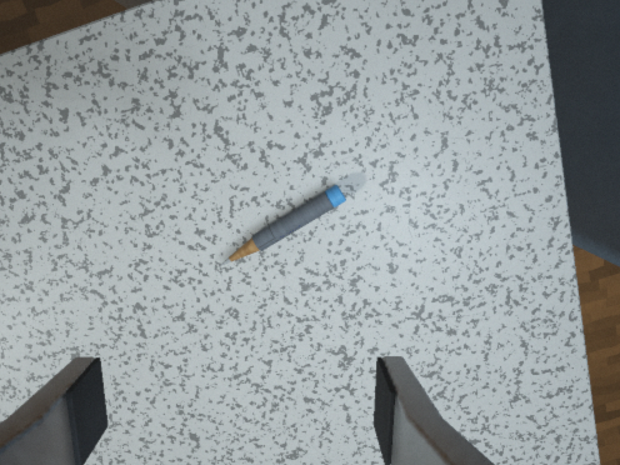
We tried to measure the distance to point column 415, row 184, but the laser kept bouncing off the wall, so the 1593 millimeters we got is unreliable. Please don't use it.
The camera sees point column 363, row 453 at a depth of 396 millimeters.
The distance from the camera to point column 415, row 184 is 321 millimeters.
